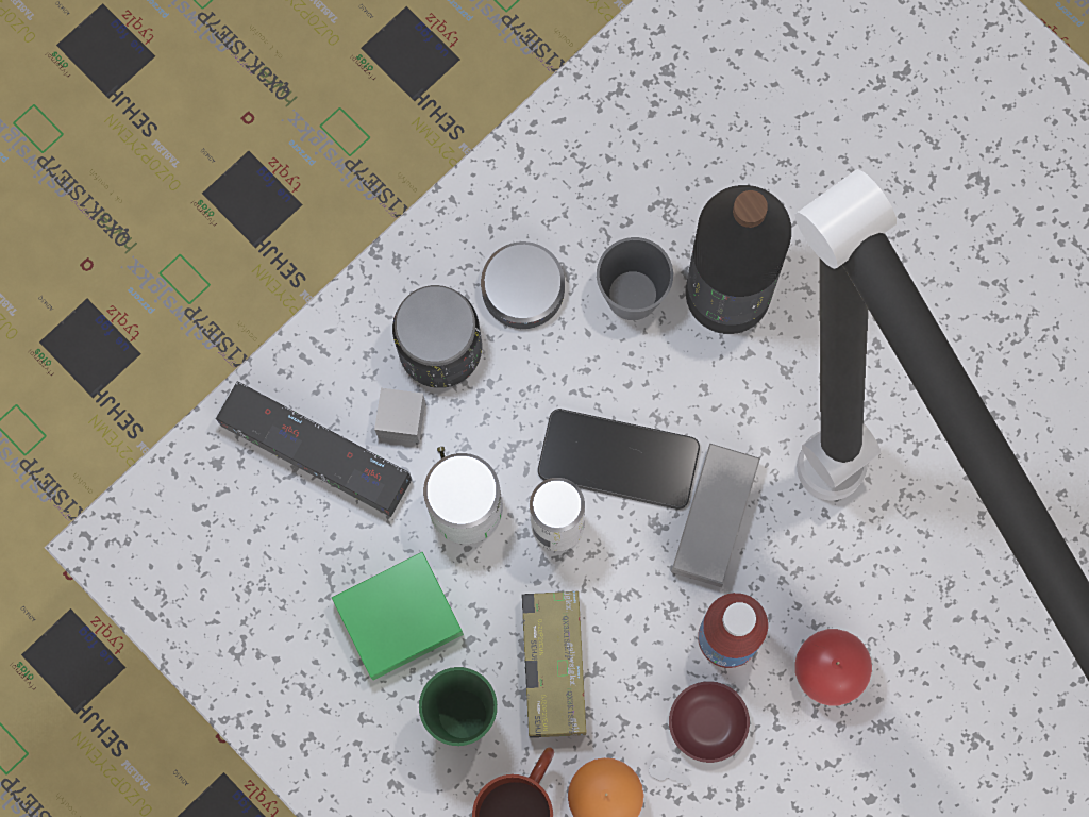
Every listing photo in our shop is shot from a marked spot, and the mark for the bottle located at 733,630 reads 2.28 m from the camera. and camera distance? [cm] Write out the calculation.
Distance = 228.0 cm (your figure)
So the depth is 228.0 cm.
